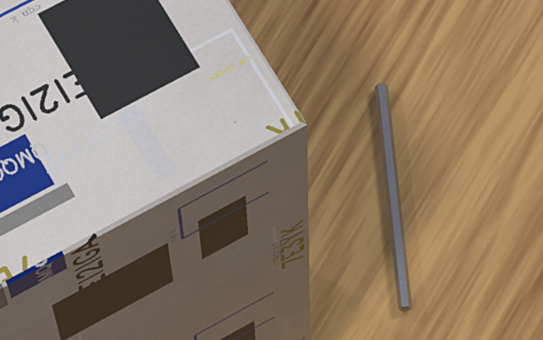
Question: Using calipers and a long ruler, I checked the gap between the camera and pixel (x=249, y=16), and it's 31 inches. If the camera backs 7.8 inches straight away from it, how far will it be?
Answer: 38.8 inches

